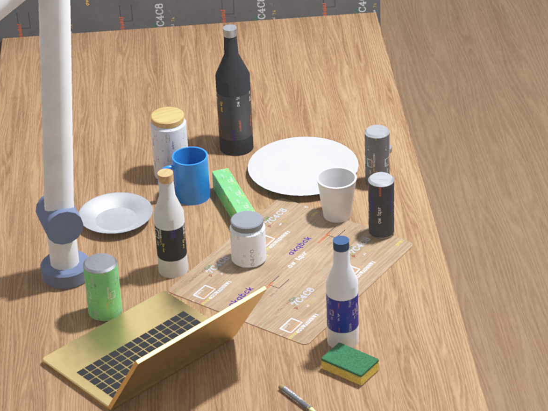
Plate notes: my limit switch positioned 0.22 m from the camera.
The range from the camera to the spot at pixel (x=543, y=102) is 5.38 m.
